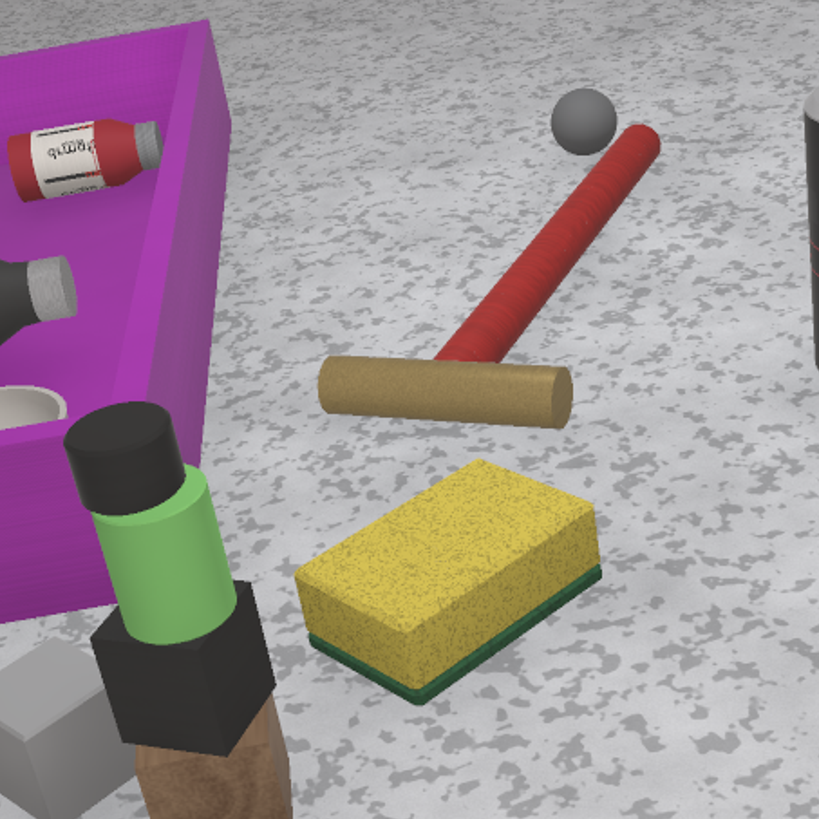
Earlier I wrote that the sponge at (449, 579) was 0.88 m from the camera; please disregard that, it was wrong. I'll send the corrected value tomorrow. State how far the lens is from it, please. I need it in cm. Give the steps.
Actual span ~ 10.3 cm
Opposite edges: (329, 655), (579, 499)
Span in the image = sqrt((579 - 329)**2 + (655 - 499)**2) = 295 px
Focal length ~ 1610 px
Distance from the camera = focal length * actual span / span in the image = 1610 * 10.3 / 295 = 56.2 cm
